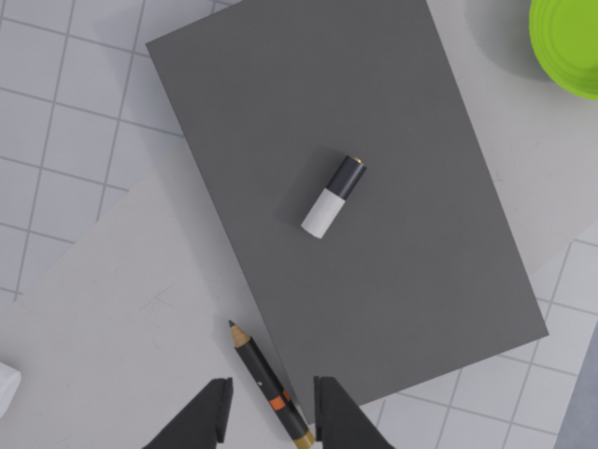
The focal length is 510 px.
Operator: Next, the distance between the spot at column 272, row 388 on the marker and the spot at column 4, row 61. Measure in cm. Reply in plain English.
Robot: Just about 27.6 centimetres.
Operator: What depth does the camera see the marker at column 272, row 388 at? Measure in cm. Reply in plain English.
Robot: About 33.4 centimetres from the camera.
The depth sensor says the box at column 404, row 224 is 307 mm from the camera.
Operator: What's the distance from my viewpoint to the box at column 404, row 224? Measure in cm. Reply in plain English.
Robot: 30.7 centimetres from the camera.
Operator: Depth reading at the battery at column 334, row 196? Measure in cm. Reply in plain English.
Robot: The depth is 29.2 centimetres.
